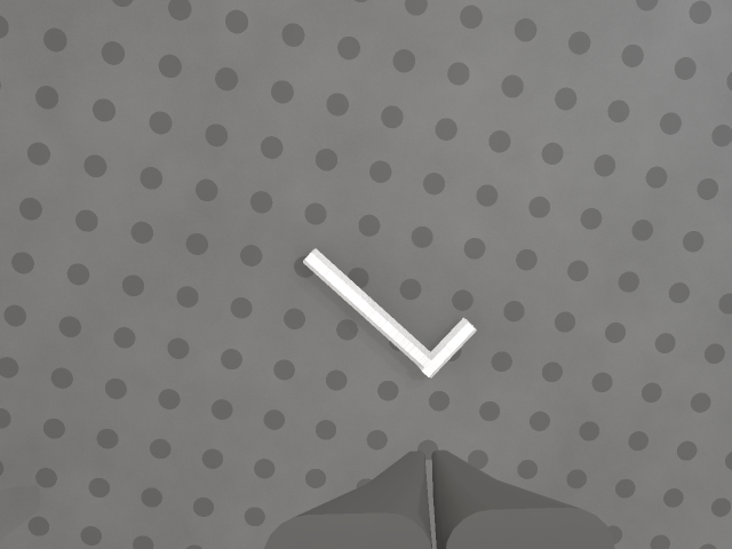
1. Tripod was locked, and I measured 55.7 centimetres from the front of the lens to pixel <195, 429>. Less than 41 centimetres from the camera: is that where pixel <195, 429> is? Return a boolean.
False
